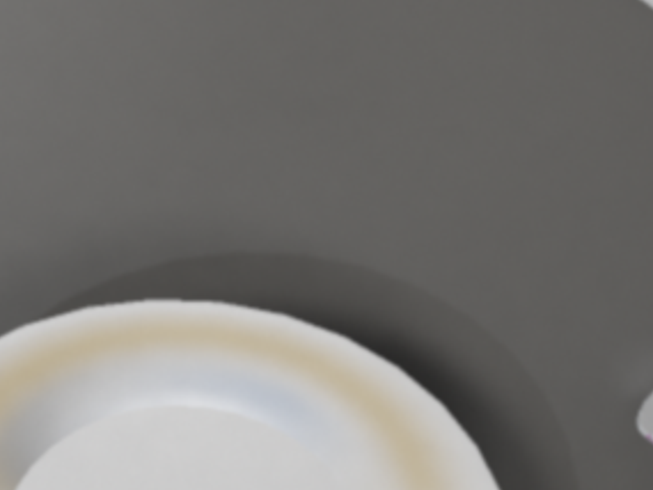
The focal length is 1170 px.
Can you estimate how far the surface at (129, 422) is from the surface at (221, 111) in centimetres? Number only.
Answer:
7.1
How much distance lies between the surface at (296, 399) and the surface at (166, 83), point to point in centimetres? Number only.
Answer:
7
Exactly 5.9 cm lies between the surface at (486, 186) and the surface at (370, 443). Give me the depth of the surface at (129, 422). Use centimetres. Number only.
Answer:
24.9
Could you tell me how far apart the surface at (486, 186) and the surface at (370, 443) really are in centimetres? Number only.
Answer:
5.9
